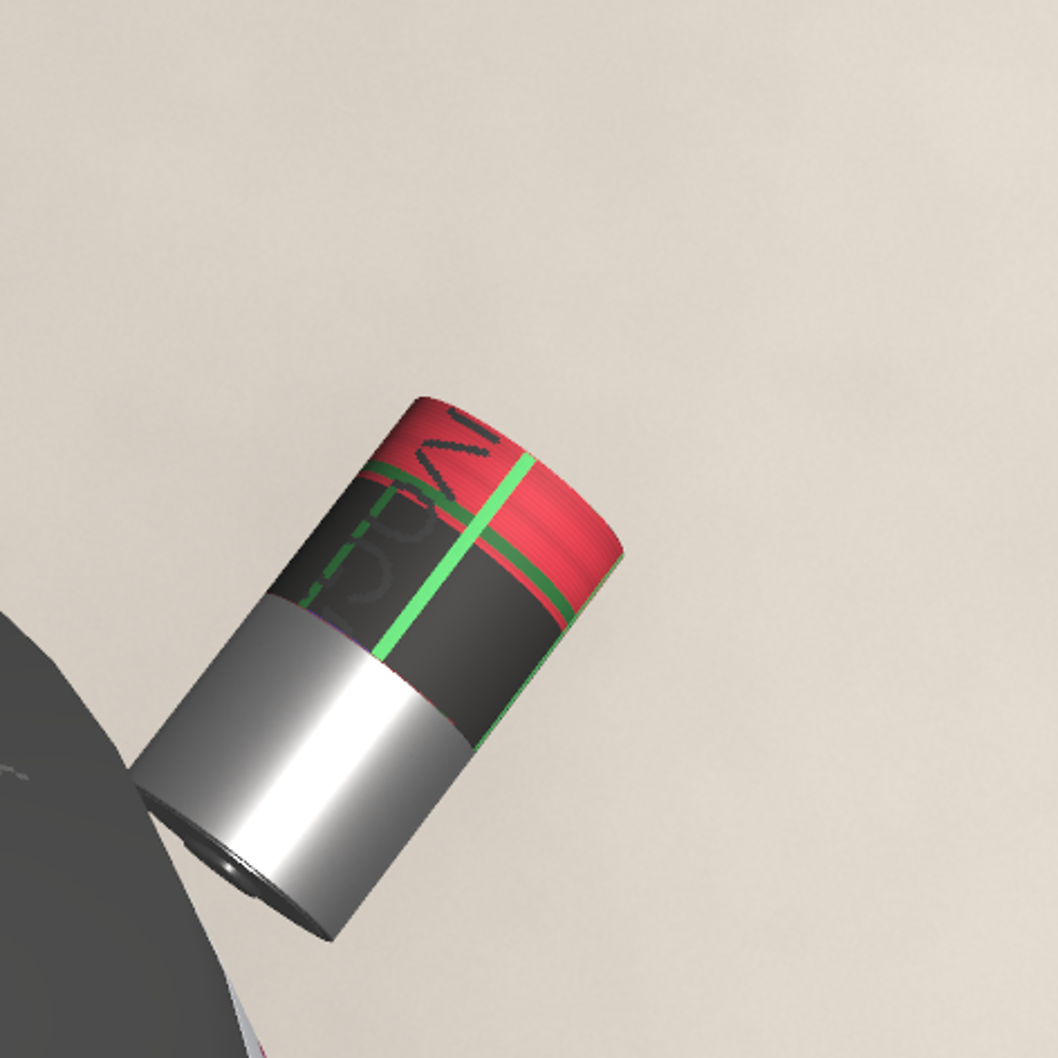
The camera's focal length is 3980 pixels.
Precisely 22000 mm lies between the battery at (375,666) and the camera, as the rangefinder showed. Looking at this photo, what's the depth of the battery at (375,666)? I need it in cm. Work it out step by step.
22000 mm can't be right, so I'll go by the picture.
True size ≈ 6.4 cm
Endpoints: (217, 873), (532, 457)
Size in the image = √((532 - 217)² + (873 - 457)²) = 522 px
Depth = focal length × true size / size in the image = 3980 × 6.4 / 522 = 48.8 cm
